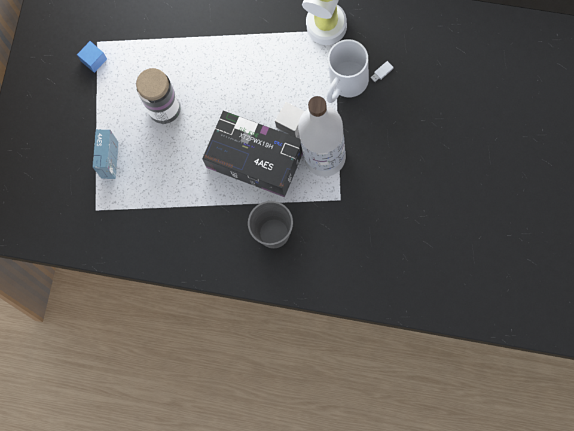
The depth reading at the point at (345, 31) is 2.51 meters.
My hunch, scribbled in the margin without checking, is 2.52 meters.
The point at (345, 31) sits 2.51 meters from the camera.
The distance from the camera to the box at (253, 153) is 2.41 meters.
